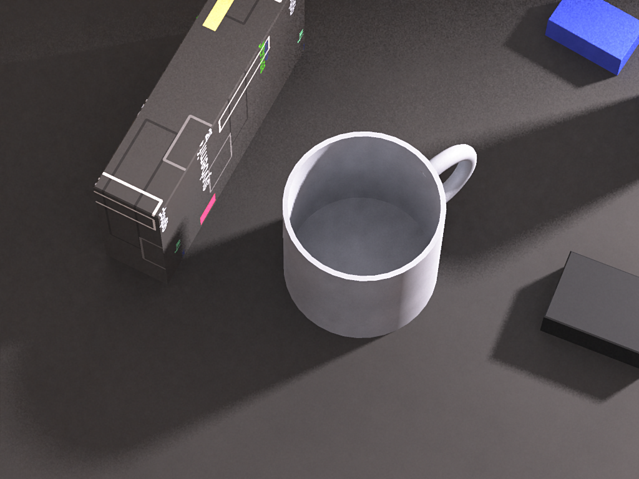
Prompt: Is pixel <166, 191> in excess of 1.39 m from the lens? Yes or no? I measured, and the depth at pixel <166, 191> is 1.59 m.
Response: yes

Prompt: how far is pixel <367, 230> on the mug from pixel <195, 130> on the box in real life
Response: 0.17 m

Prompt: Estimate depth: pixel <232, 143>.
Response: 1.69 m

